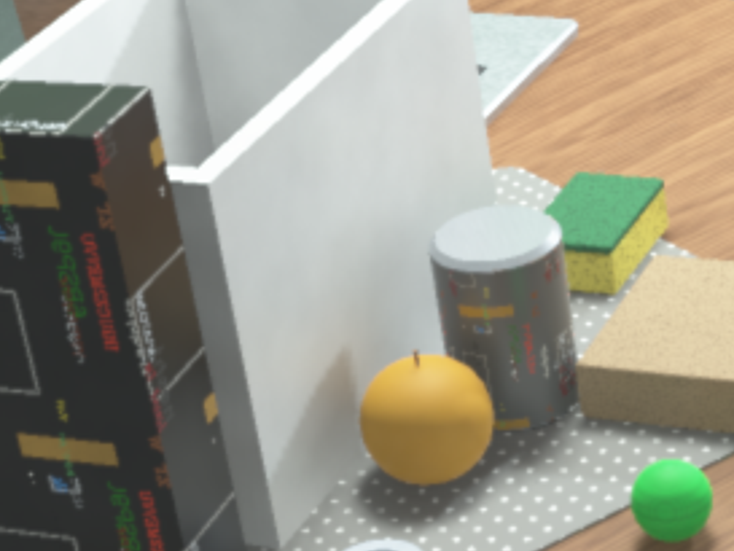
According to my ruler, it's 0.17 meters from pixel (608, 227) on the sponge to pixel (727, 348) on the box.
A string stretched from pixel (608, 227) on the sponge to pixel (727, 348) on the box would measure 0.17 meters.
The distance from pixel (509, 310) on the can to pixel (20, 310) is 0.3 meters.
